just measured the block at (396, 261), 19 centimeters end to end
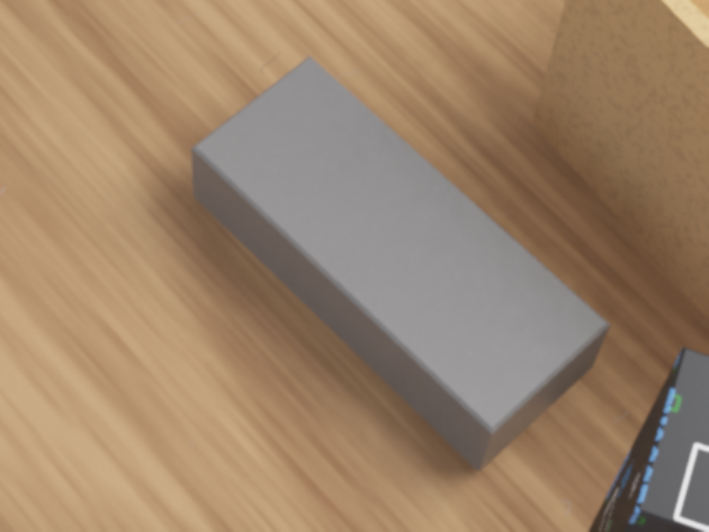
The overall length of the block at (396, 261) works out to 19 centimeters.
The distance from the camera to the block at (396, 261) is 79.4 centimeters.
